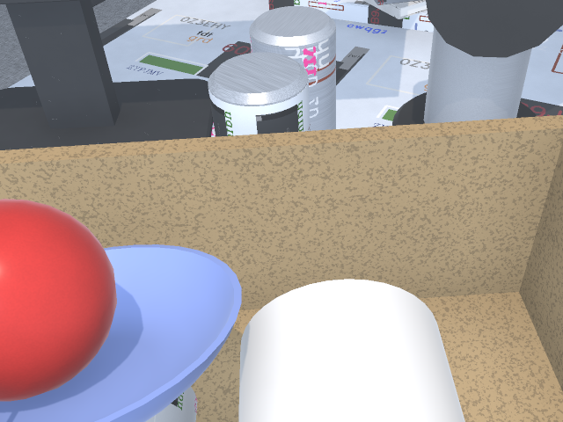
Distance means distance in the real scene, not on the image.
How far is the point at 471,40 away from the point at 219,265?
Around 0.214 m
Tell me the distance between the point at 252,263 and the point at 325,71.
Around 0.126 m
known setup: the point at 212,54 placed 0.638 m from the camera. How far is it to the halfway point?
0.319 m
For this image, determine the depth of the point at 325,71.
Around 0.37 m
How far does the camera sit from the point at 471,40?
Around 0.364 m
